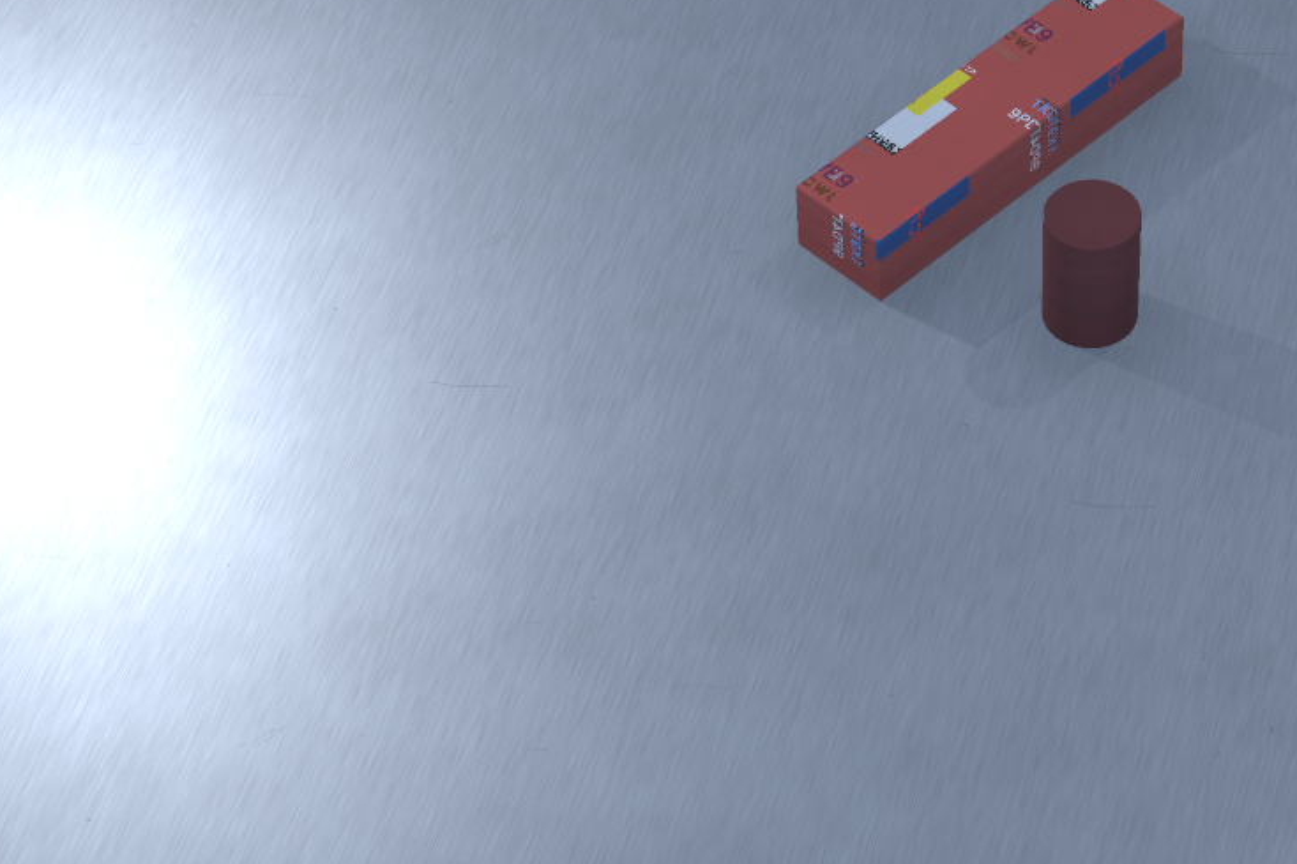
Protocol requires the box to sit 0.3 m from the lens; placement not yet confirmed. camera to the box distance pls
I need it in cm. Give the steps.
True size ≈ 5.7 cm
Edge pixels: (950, 76), (1032, 185)
Apparent size = √((1032 - 950)² + (185 - 76)²) = 136 px
Focal length ≈ 4280 px
Distance from the camera = focal length × true size / apparent size = 4280 × 5.7 / 136 = 179.4 cm
